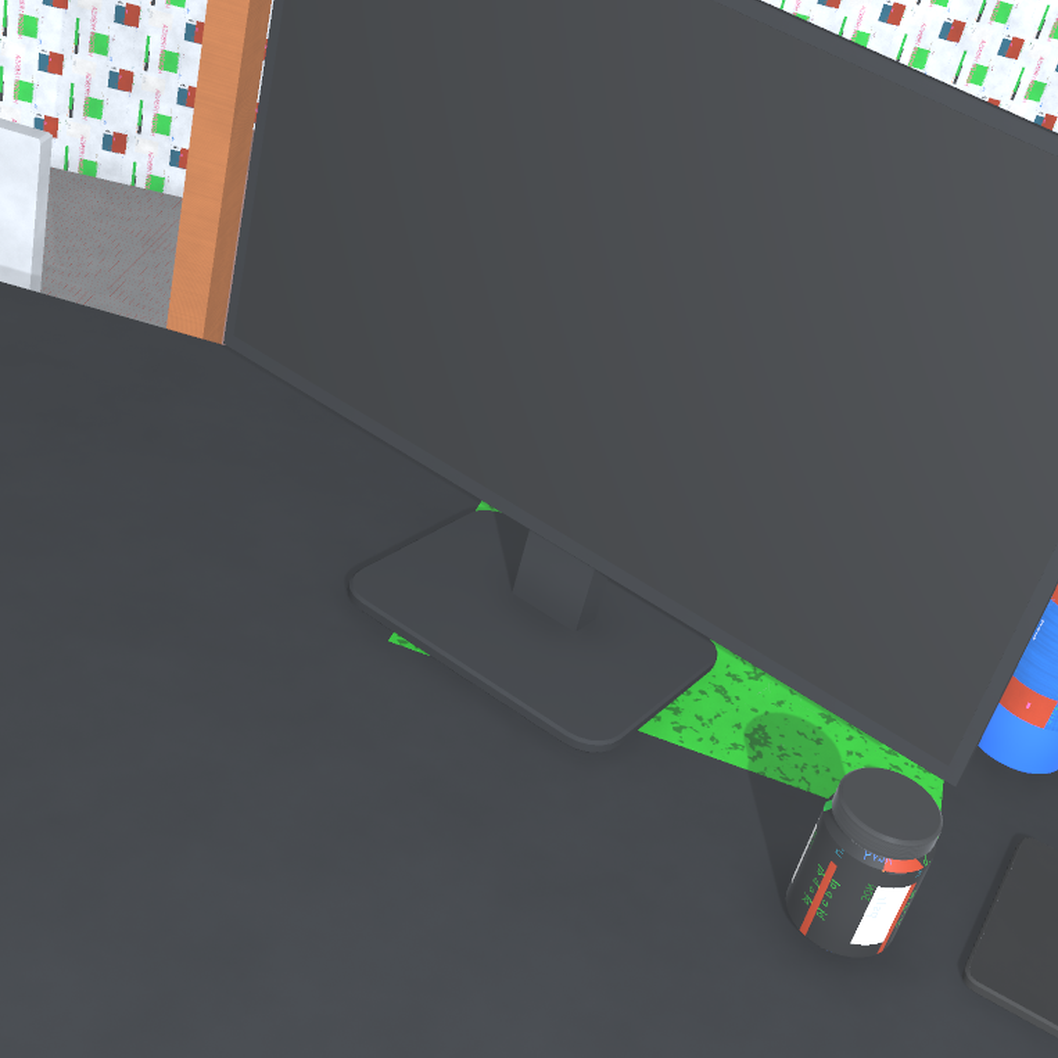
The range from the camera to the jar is 861 millimetres.
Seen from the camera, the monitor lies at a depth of 932 millimetres.
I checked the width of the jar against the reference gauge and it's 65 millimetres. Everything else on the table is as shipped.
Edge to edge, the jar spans 65 millimetres.
